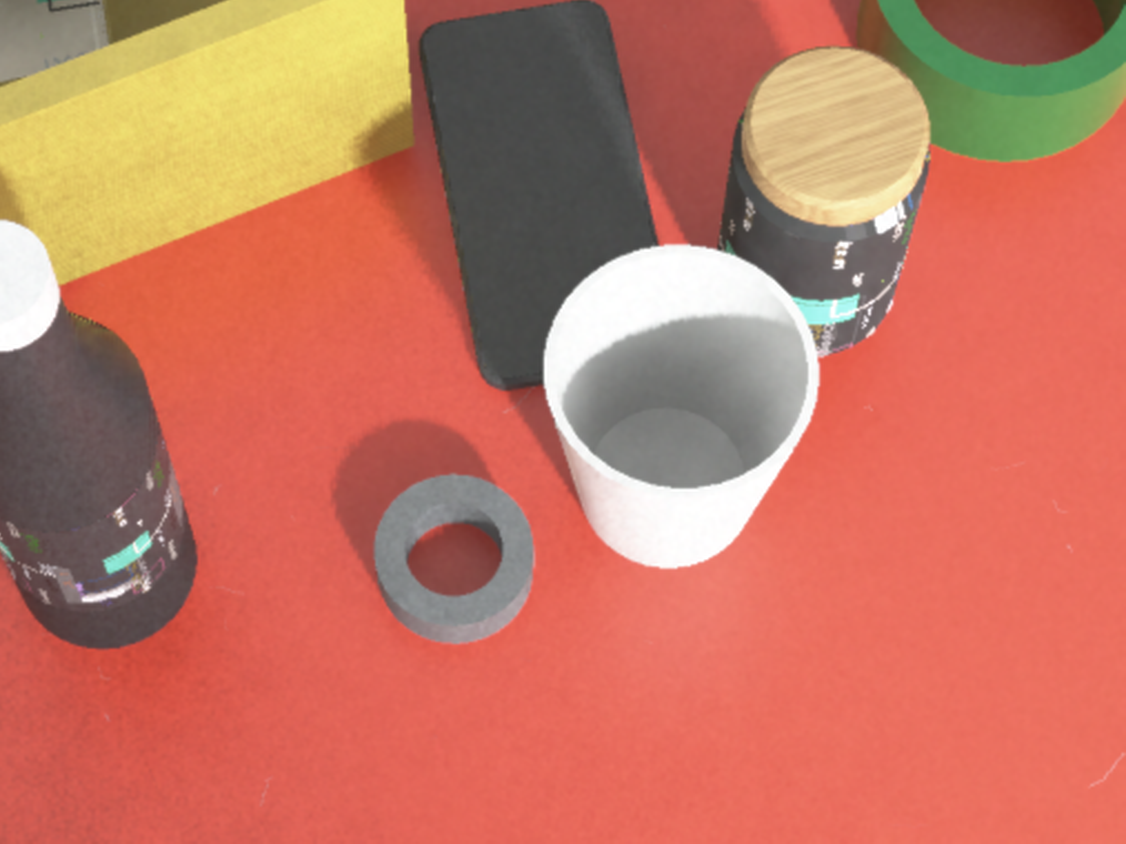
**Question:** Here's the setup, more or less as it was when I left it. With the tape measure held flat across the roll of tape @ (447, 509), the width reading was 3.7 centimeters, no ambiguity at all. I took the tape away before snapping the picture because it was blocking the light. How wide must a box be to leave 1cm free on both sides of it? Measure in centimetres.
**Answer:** 5.7

